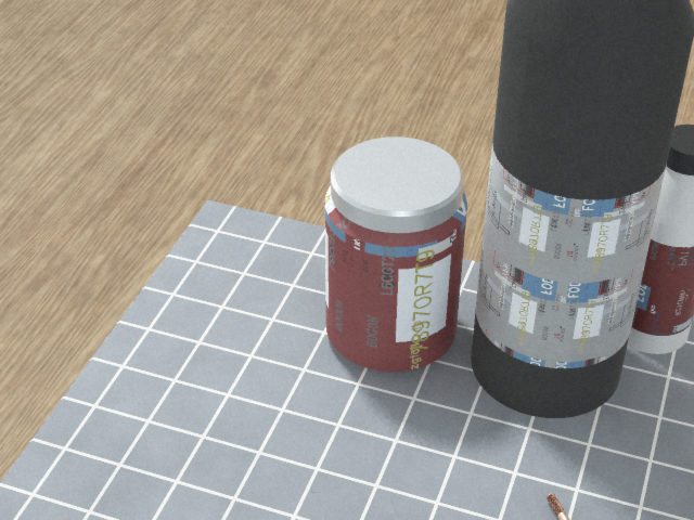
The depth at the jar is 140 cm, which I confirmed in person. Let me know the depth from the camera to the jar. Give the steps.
Depth ≈ 140.0 cm (as stated)
Answer: 140.0 cm
